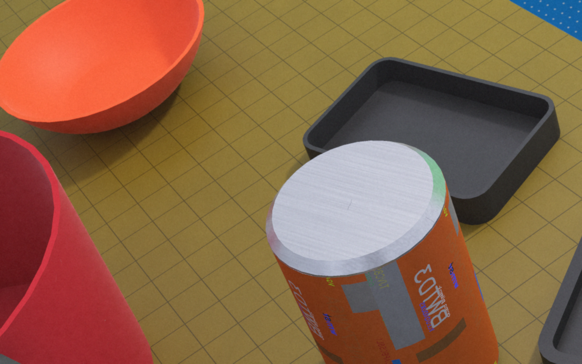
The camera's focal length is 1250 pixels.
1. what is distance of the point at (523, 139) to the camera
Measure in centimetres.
64.4
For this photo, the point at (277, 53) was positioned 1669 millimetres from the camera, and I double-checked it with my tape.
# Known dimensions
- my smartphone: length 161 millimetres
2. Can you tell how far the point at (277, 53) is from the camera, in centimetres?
166.9
